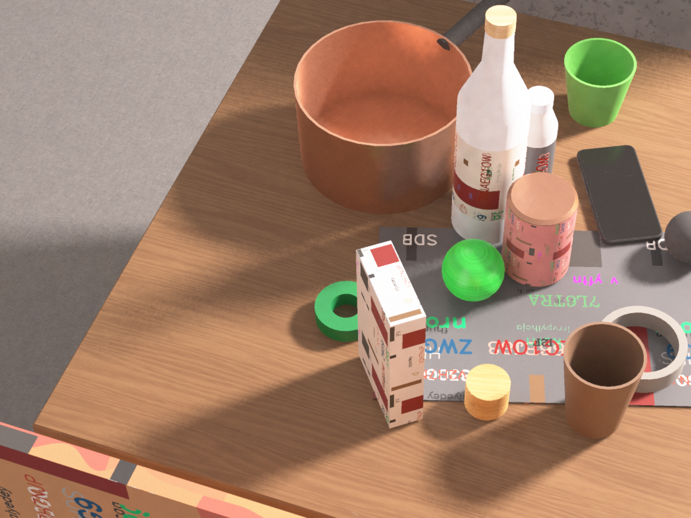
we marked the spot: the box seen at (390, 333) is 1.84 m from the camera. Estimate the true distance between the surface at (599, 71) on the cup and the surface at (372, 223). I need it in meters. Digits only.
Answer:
0.46
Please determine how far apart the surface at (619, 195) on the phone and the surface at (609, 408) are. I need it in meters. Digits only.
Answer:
0.45
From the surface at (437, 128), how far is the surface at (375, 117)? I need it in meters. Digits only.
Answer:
0.1
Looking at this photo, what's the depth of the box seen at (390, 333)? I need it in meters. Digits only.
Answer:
1.84
